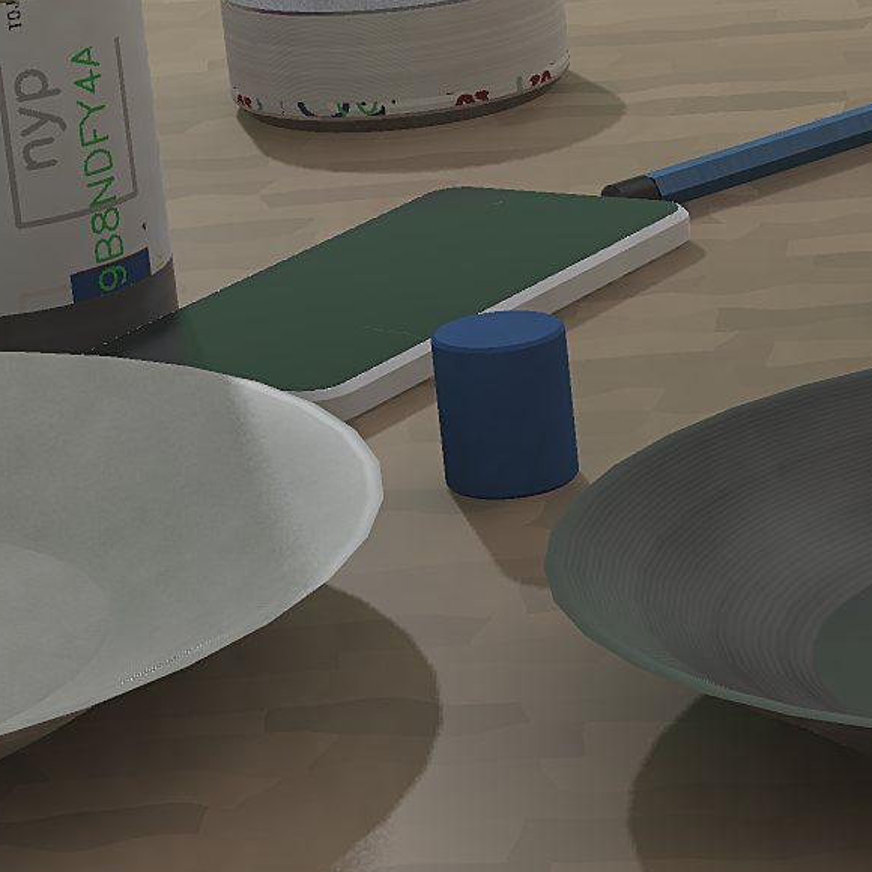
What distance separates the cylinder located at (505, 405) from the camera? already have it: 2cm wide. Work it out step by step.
Real size ≈ 2.0 cm, as given
Edge pixels: (437, 411), (572, 398)
Size in pixels = √((572 - 437)² + (411 - 398)²) = 136 px
Focal length ≈ 4400 px
Depth = focal length × real size / size in pixels = 4400 × 2.0 / 136 = 64.7 cm
